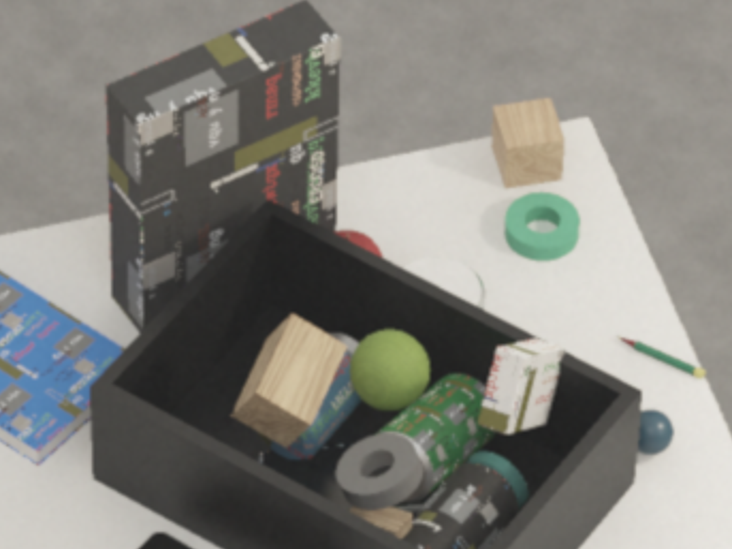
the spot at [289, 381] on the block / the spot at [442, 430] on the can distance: 0.14 m.
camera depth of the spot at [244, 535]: 4.35 m.
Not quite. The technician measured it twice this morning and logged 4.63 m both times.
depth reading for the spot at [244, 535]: 4.63 m.
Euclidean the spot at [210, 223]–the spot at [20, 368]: 0.22 m.
